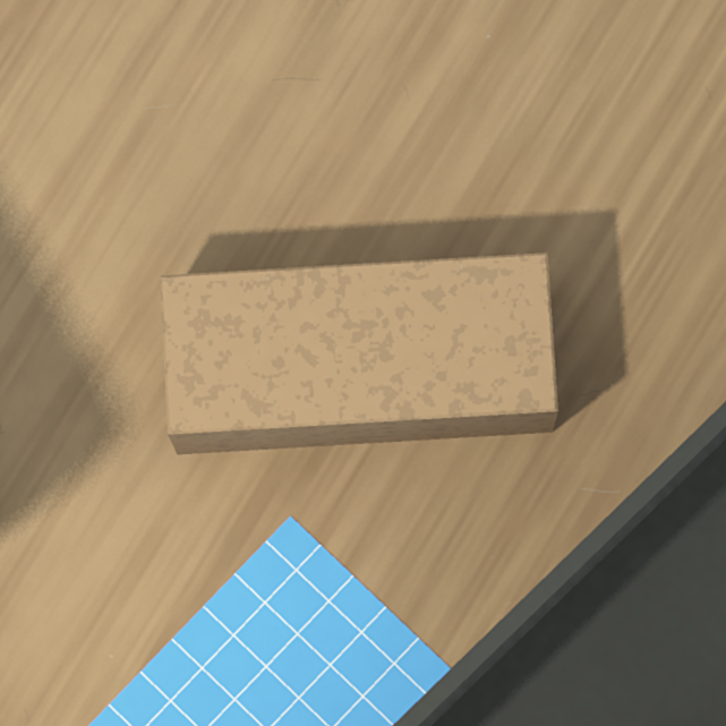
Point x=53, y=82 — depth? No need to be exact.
122 cm
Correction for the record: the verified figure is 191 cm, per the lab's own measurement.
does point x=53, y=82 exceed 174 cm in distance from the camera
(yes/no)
yes
